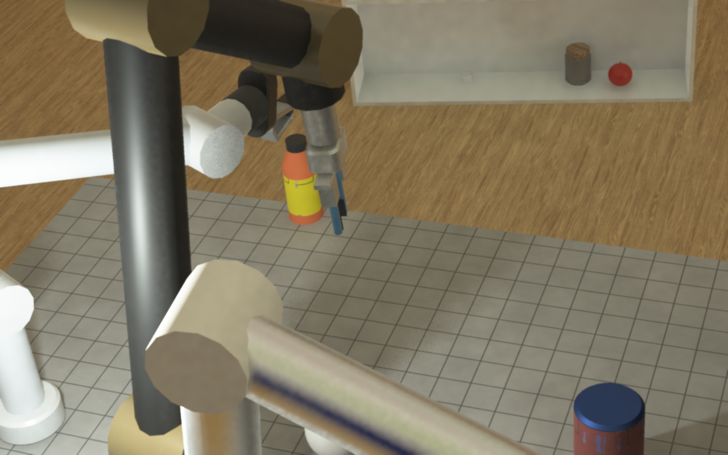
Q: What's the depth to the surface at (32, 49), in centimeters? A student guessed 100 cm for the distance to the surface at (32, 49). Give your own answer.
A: around 411 cm
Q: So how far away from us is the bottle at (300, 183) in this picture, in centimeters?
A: around 193 cm
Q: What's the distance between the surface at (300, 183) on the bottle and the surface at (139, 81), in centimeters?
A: around 69 cm
